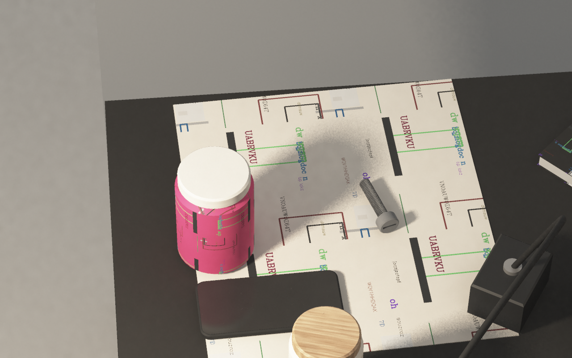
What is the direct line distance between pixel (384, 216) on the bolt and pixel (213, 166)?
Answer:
0.2 metres
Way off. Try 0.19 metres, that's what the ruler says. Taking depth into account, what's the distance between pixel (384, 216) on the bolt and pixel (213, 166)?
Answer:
0.19 metres
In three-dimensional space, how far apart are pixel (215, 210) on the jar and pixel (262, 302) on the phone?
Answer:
0.11 metres
